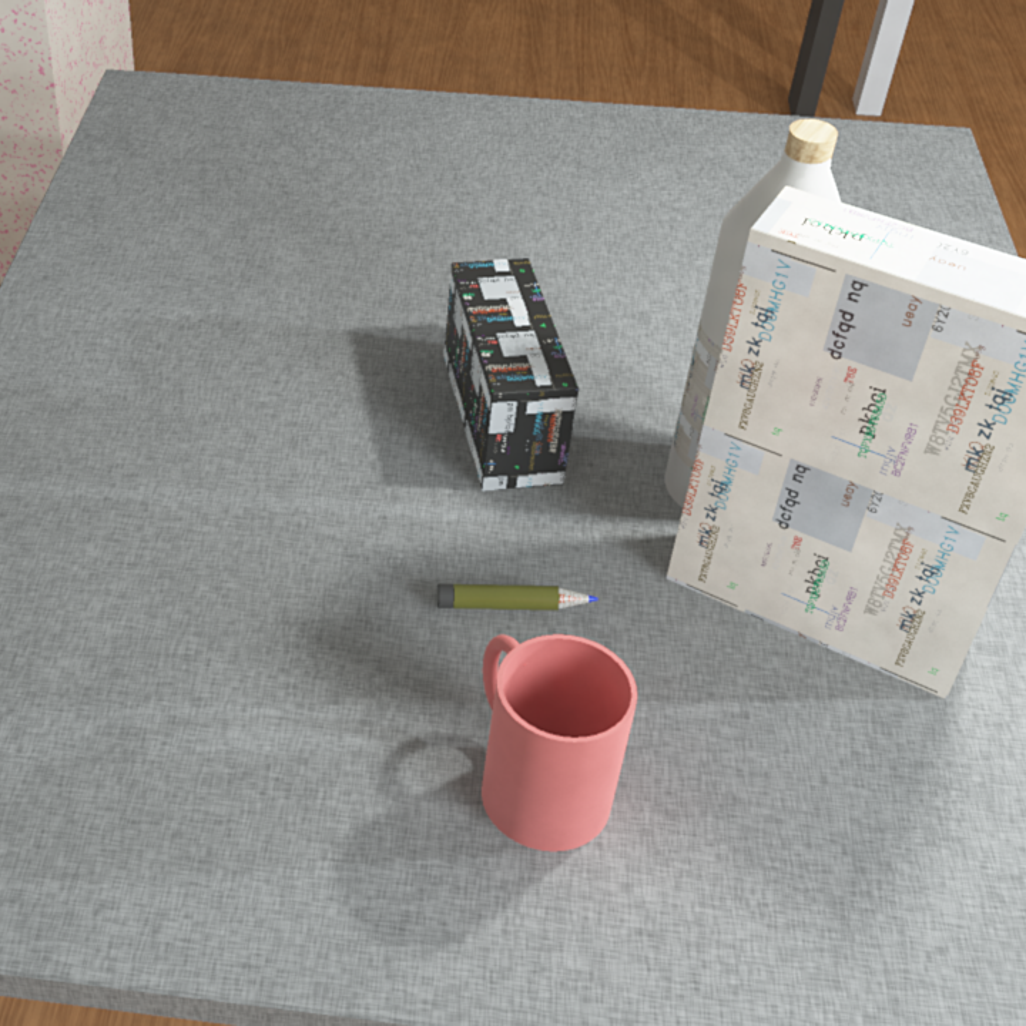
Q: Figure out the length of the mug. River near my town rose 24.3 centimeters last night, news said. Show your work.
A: Distance from the camera: about 93.1 cm
Endpoints: (558, 850), (560, 636)
Span in the image = sqrt((560 - 558)^2 + (850 - 636)^2) = 214 px
Focal length: about 1500 px
Real span = distance from the camera * span in the image / focal length = 93.1 * 214 / 1500 = 13.3 cm
